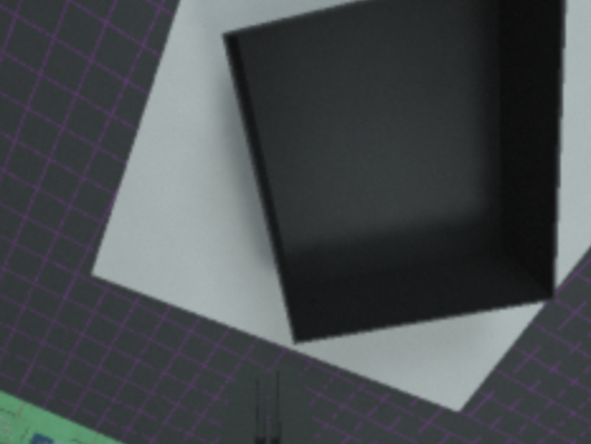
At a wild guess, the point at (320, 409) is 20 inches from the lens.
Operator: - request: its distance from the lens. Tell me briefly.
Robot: Its depth is about 18.5 inches.
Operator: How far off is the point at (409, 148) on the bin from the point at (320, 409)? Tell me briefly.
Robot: roughly 10.2 inches
